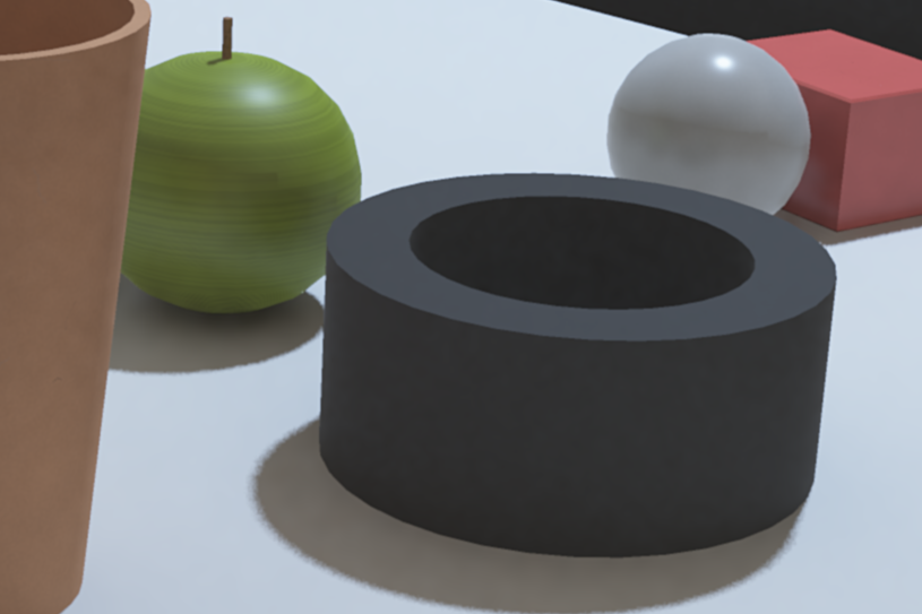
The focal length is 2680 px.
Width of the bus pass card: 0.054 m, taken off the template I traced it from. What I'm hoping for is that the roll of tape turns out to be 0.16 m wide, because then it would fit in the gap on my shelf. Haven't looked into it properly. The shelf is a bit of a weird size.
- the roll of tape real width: 0.108 m
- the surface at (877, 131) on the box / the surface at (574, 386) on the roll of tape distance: 0.251 m
